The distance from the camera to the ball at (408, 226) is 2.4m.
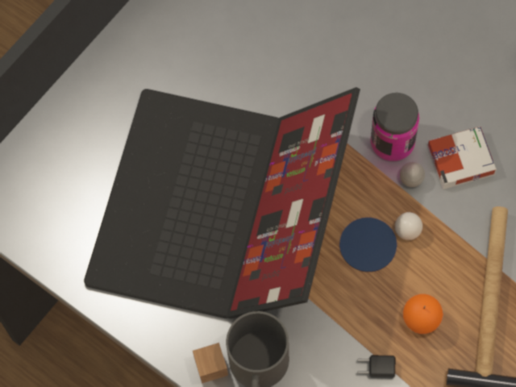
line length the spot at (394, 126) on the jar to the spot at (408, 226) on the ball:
0.16m.
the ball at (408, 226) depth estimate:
2.4m.
